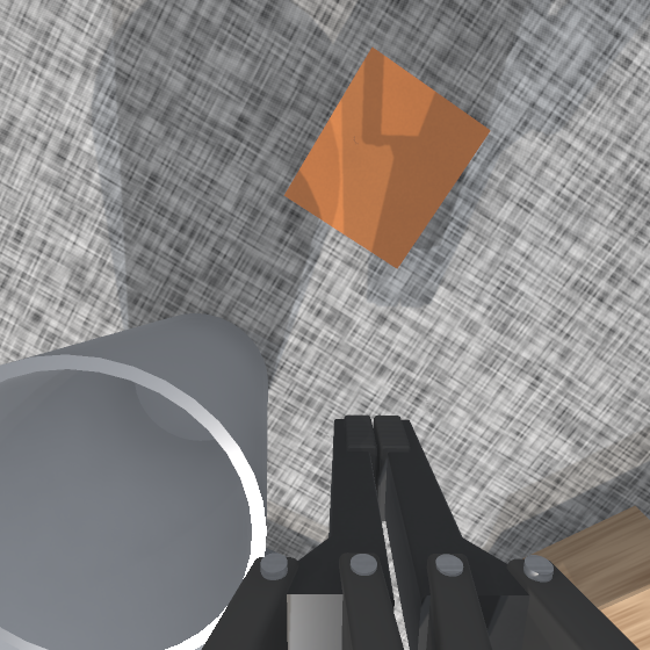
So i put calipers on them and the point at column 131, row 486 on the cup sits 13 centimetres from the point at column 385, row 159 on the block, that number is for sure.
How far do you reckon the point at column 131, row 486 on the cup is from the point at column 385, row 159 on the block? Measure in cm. 13 centimeters
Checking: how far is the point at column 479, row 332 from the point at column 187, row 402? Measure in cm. 12.2 centimeters
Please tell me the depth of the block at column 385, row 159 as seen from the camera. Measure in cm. 13.2 centimeters
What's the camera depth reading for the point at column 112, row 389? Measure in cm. 17.1 centimeters
